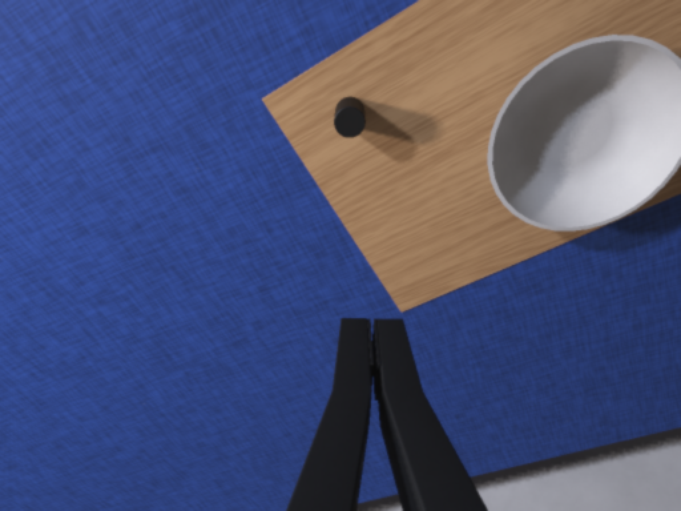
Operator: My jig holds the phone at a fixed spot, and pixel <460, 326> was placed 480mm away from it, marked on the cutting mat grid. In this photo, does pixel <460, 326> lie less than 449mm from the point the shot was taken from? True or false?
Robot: False.
